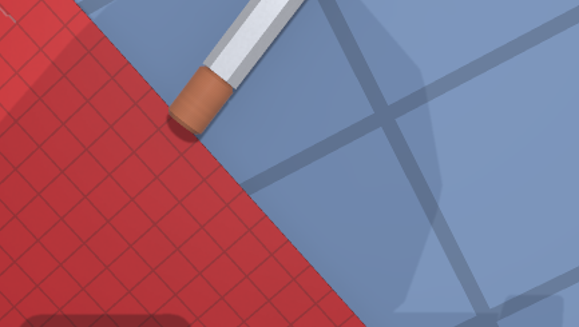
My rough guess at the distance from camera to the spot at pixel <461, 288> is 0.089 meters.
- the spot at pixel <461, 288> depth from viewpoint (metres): 0.173
